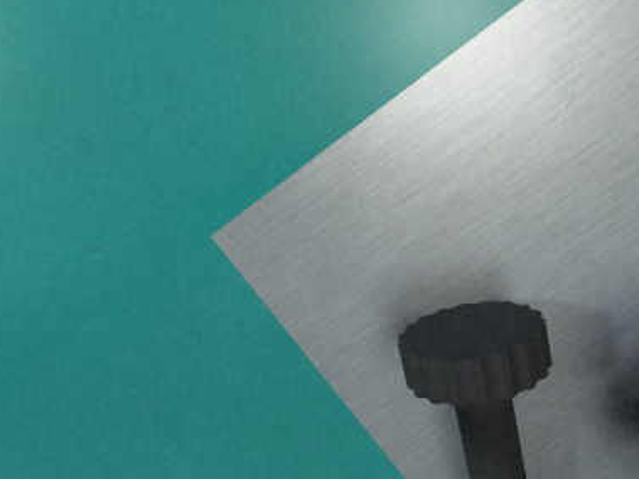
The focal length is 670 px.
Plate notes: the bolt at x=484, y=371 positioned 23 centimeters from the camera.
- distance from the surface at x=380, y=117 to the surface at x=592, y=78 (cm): 8
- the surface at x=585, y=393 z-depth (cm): 29
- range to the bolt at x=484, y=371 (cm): 23
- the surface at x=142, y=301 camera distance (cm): 28
